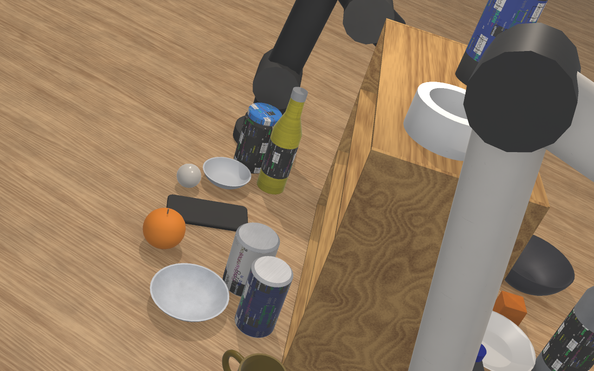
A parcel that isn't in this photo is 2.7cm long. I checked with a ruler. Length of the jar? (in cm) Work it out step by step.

Distance from the camera ≈ 137.3 cm
Edge pixels: (244, 164), (268, 104)
Size in the image = sqrt((268 - 244)^2 + (164 - 104)^2) = 65 px
Focal length ≈ 650 px
True size = distance from the camera * size in the image / focal length = 137.3 * 65 / 650 = 13.7 cm
